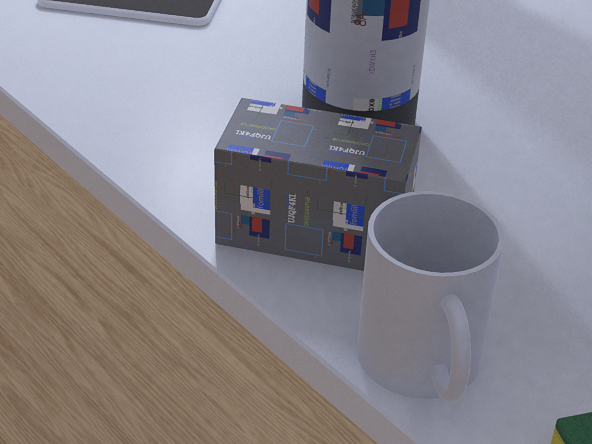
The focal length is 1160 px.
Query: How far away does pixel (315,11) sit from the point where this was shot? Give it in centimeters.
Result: 81 cm
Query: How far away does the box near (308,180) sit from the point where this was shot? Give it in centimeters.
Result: 72.3 cm
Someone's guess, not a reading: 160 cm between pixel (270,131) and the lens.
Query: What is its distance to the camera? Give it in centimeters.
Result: 74.3 cm
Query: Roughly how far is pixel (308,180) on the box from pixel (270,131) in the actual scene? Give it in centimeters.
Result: 4.4 cm
